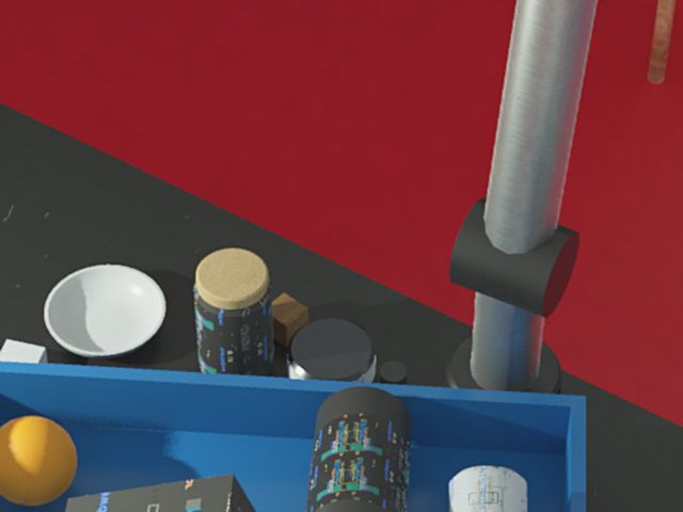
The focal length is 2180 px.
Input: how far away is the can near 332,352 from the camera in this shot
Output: 6.8 feet
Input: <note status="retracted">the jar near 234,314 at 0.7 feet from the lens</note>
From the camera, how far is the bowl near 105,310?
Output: 7.1 feet
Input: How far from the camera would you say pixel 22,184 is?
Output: 7.5 feet
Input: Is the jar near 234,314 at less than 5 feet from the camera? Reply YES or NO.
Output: NO
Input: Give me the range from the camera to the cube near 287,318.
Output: 7 feet
